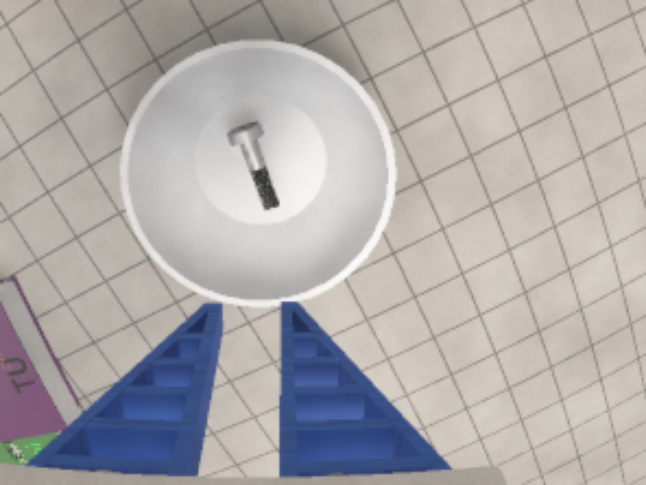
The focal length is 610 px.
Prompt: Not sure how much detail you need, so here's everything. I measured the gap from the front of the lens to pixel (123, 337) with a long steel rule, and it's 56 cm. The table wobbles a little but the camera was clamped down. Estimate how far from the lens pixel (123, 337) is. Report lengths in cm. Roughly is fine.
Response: 56 cm

